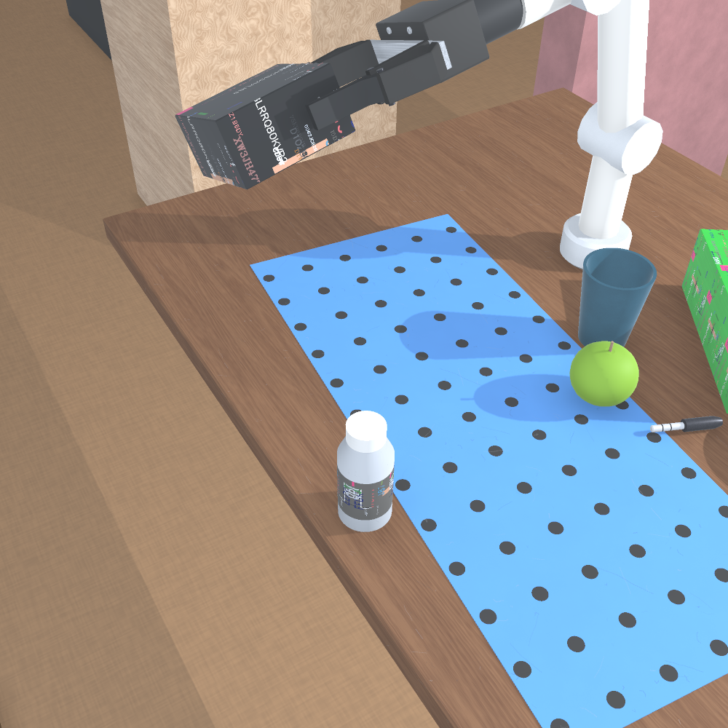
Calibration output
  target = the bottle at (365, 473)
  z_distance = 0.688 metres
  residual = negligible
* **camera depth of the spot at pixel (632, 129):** 0.902 metres
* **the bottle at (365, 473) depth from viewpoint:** 0.688 metres
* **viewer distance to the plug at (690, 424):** 0.821 metres
